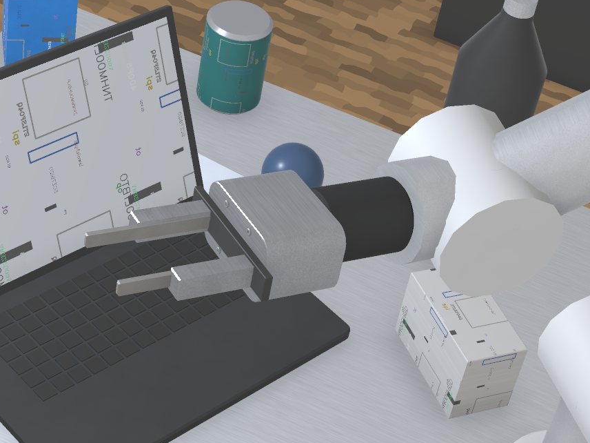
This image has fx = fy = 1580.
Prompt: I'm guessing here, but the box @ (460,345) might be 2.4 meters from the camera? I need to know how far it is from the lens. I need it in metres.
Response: 1.46

